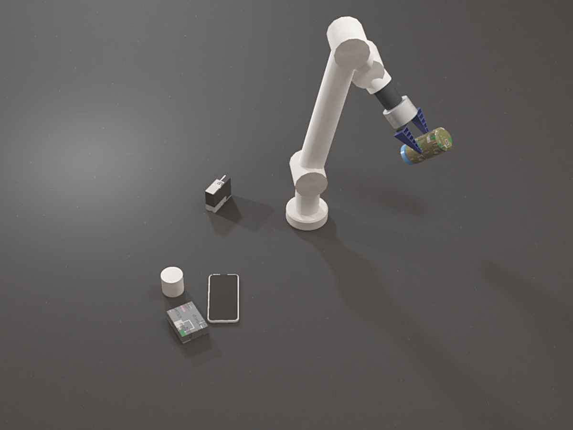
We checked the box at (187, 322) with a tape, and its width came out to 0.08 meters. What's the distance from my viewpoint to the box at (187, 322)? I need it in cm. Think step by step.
True size = 8.0 cm, as given
Opposite edges: (174, 330), (200, 314)
Apparent size = √((200 − 174)² + (330 − 314)²) = 31 px
Focal length ≈ 950 px
Distance = focal length × true size ÷ apparent size = 950 × 8.0 ÷ 31 = 245.2 cm
